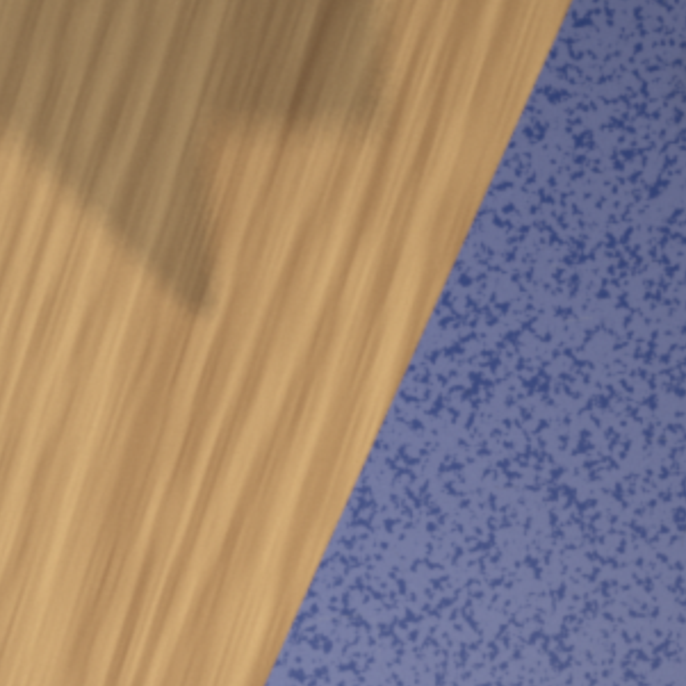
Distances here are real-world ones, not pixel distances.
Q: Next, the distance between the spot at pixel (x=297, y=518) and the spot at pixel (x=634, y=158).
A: 15 centimetres.
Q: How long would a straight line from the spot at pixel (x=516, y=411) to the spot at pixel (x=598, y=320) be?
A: 4 centimetres.
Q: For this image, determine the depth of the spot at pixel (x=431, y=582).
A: 25 centimetres.
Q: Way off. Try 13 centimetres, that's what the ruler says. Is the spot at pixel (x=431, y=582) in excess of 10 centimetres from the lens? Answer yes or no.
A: Yes.
